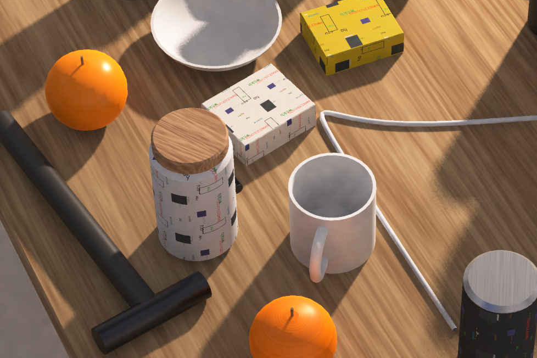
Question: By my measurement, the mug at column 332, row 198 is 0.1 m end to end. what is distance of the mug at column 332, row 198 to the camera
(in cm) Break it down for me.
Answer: Real span ~ 10.0 cm (as stated)
Edges: (332, 152), (332, 273)
Apparent span = 273 - 152 = 121 px
Focal length ~ 2050 px
Distance from the camera = focal length * real span / apparent span = 2050 * 10.0 / 121 = 169.4 cm
